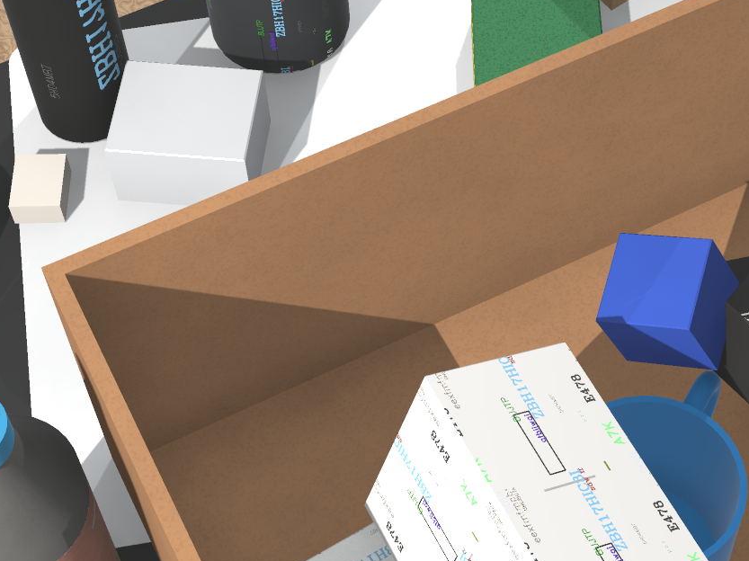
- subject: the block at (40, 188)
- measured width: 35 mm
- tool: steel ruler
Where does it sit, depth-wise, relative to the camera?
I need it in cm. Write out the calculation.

True size ≈ 3.5 cm, as given
Edge pixels: (11, 188), (68, 188)
Apparent size = 68 − 11 = 57 px
Focal length ≈ 1800 px
Depth = focal length × true size ÷ apparent size = 1800 × 3.5 ÷ 57 = 110.5 cm
